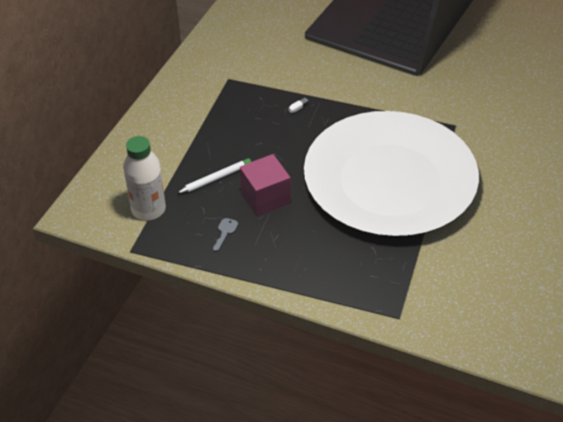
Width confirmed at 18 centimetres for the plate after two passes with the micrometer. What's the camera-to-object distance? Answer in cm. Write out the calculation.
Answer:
Actual size = 18.0 cm (your figure)
Opposite edges: (305, 173), (478, 173)
Apparent size = 478 - 305 = 173 px
Focal length ~ 970 px
Distance from the camera = focal length * actual size / apparent size = 970 * 18.0 / 173 = 100.9 cm
